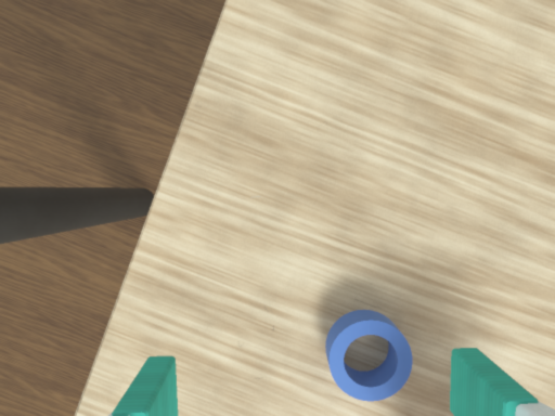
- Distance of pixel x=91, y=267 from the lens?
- 115 centimeters
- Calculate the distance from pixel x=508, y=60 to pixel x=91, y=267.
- 121.2 centimeters
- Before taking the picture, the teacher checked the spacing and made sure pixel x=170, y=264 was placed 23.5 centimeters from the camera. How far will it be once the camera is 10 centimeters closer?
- 13.5 centimeters
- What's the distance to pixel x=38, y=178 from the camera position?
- 114 centimeters
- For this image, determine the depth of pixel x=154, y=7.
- 110.5 centimeters
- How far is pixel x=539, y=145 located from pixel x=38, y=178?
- 129.3 centimeters
